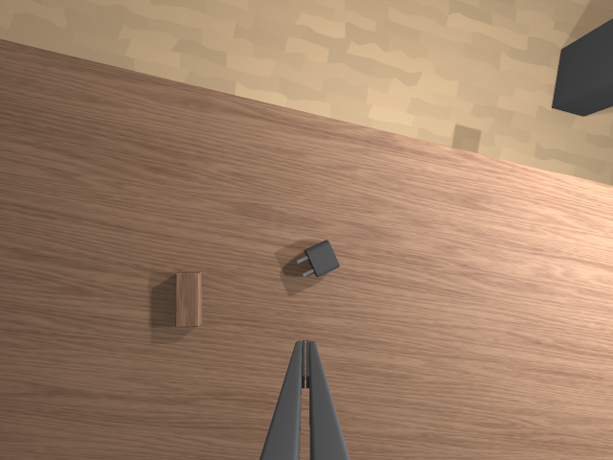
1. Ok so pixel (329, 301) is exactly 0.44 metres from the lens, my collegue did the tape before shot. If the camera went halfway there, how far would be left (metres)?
0.22
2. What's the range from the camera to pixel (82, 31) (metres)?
1.099
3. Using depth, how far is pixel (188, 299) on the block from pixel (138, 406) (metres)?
0.153
